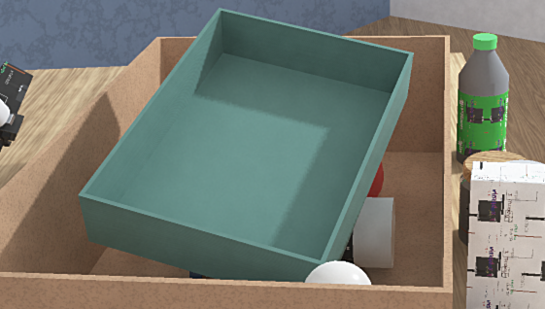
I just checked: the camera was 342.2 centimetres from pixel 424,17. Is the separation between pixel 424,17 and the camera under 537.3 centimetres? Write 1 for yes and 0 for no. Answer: 1
